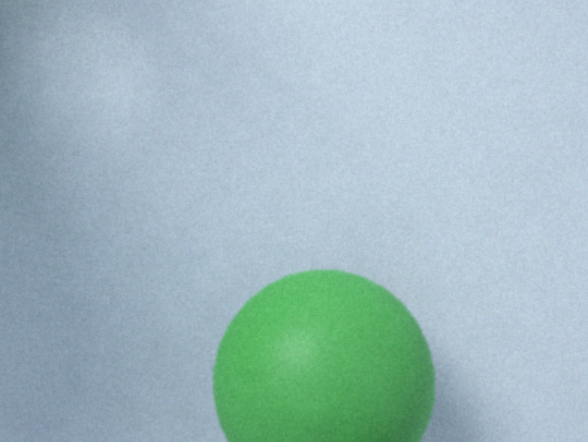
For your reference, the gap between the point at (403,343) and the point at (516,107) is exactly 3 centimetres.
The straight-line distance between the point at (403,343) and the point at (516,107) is 3 centimetres.
